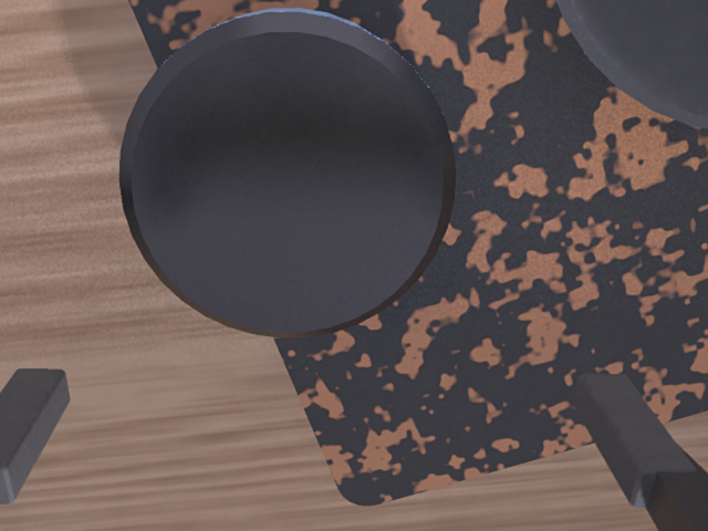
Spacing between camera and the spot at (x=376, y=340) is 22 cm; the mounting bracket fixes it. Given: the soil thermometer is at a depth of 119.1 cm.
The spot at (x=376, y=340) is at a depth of 22 cm.
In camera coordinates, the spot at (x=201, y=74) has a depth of 15 cm.
